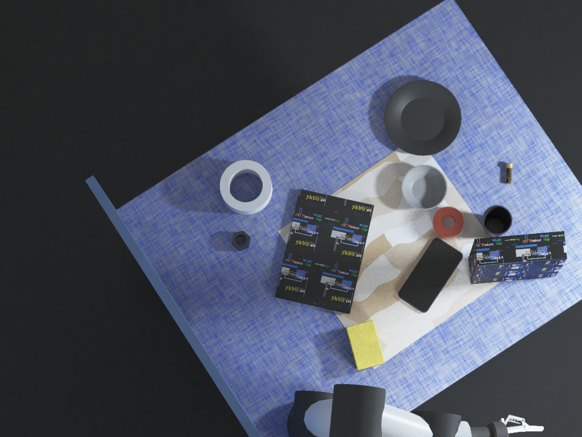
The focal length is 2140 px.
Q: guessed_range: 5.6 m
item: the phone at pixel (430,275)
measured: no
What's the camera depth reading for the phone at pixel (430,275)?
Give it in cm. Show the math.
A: True size ~ 15.9 cm
Edge pixels: (411, 304), (450, 245)
Size in the image = sqrt((450 - 411)**2 + (304 - 245)**2) = 71 px
Distance from the camera = focal length * true size / size in the image = 2140 * 15.9 / 71 = 479.2 cm
